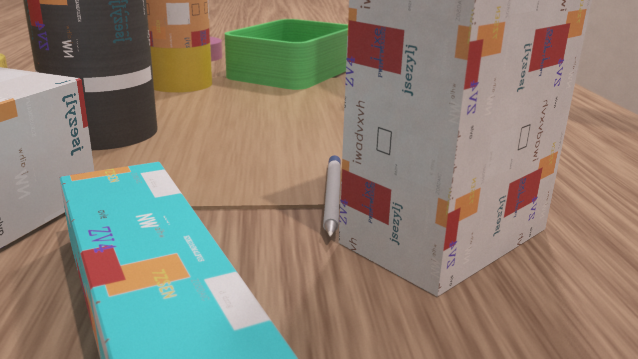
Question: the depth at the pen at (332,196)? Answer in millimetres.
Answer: 316

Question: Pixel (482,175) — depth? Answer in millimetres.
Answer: 242

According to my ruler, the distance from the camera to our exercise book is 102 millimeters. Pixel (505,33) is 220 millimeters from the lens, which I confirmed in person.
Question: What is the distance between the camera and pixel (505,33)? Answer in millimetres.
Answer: 220

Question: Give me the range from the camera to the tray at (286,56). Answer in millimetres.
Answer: 537

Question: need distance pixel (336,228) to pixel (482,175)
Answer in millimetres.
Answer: 83

